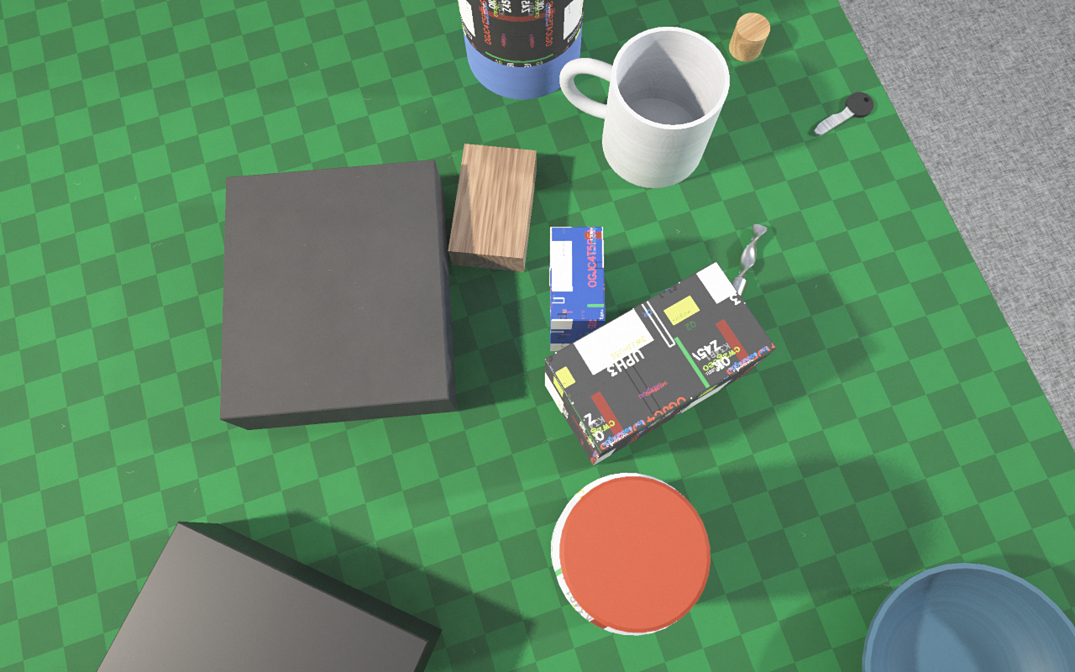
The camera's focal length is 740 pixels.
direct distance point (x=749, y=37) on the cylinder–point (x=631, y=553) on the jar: 15.7 inches
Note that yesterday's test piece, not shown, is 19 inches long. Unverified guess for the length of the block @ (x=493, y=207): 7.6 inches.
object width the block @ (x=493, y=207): 2.1 inches
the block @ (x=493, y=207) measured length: 3.4 inches
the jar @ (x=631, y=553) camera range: 13.4 inches
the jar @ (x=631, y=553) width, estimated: 2.8 inches
